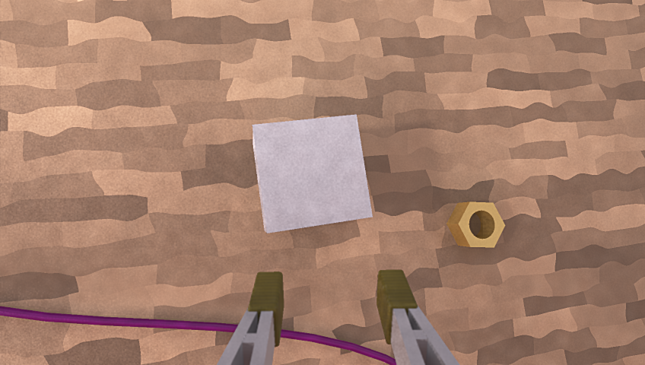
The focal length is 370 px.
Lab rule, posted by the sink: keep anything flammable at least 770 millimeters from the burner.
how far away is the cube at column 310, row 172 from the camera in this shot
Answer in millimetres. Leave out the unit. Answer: 163
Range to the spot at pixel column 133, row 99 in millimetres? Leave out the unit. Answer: 198
